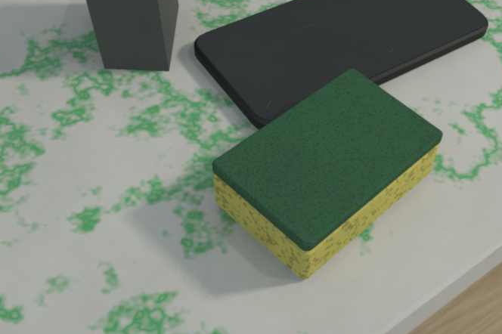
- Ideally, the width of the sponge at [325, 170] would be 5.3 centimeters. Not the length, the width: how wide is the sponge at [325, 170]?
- Roughly 6.2 centimeters
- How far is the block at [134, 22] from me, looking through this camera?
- Roughly 31 centimeters
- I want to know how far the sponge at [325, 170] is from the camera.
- Roughly 27.1 centimeters
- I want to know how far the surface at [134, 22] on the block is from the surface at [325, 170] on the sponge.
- Roughly 12.6 centimeters
